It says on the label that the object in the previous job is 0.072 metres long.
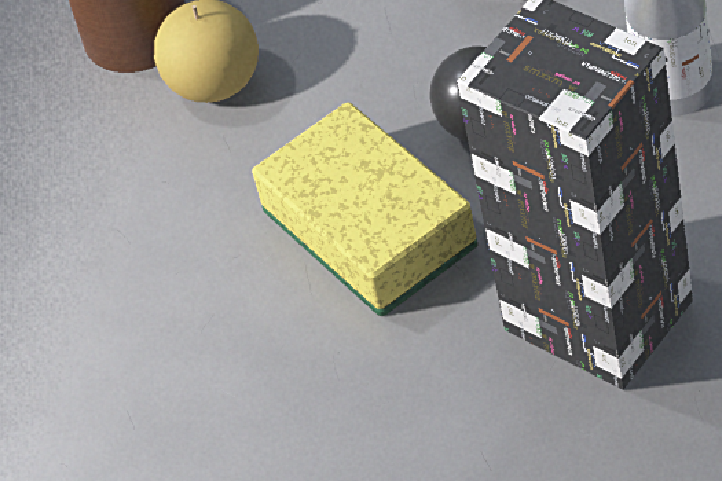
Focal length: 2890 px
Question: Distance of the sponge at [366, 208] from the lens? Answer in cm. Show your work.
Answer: Real size ≈ 11.8 cm
Edge pixels: (293, 141), (440, 274)
Size in pixels = sqrt((440 - 293)^2 + (274 - 141)^2) = 198 px
Distance = focal length * real size / size in pixels = 2890 * 11.8 / 198 = 172.2 cm
